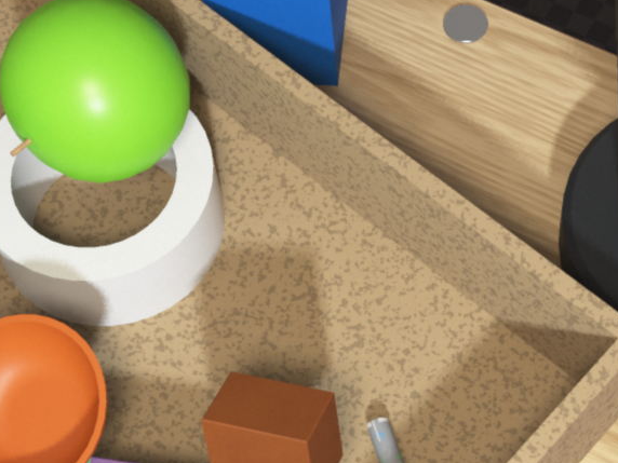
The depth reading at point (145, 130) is 30 in.
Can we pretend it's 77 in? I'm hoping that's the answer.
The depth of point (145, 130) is 30 in.
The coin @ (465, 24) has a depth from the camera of 35 in.
